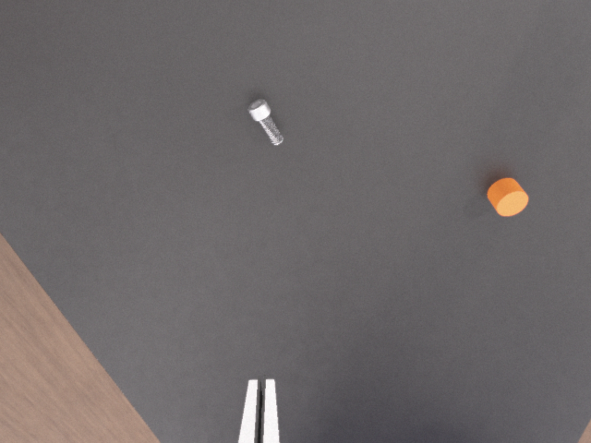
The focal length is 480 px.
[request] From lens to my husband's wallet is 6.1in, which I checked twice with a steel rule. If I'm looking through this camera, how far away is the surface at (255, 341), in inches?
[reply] roughly 23.2in
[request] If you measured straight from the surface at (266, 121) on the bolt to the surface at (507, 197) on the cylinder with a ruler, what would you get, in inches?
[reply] roughly 9.4in
